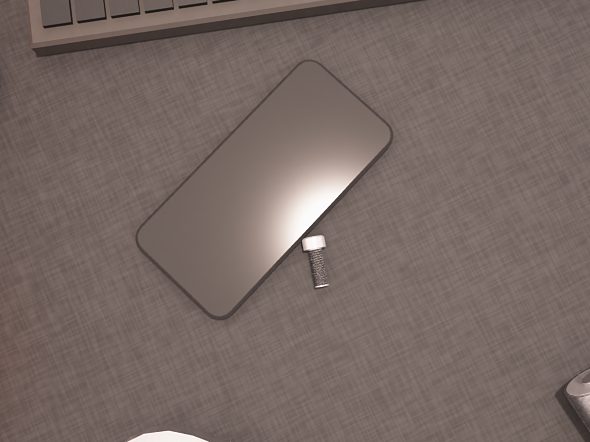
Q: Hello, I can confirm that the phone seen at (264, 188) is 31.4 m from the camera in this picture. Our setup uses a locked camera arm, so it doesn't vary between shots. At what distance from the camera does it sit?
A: That 31.4 m doesn't fit this picture. I'd estimate 31.4 cm.
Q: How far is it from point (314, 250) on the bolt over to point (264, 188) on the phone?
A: 4.4 cm or so.
